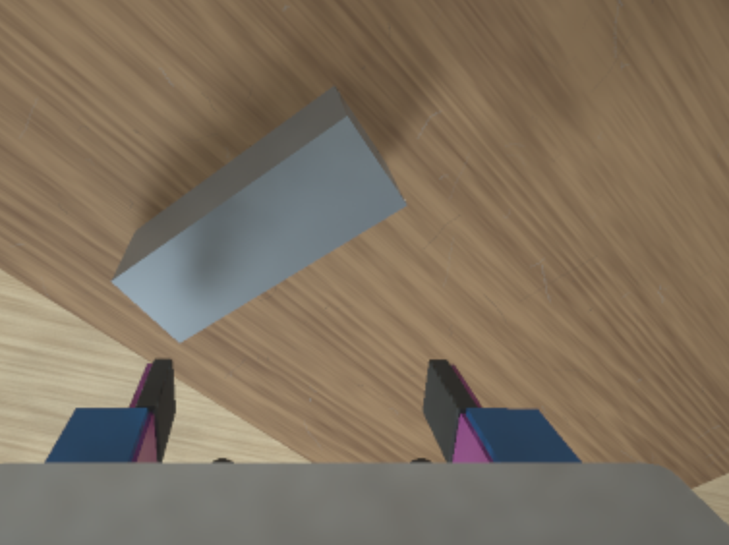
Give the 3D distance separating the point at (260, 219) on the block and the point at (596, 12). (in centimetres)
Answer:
Roughly 11 cm.
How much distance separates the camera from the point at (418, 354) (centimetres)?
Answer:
Roughly 21 cm.
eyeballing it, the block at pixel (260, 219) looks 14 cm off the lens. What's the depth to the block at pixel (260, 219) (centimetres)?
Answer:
Roughly 13 cm.
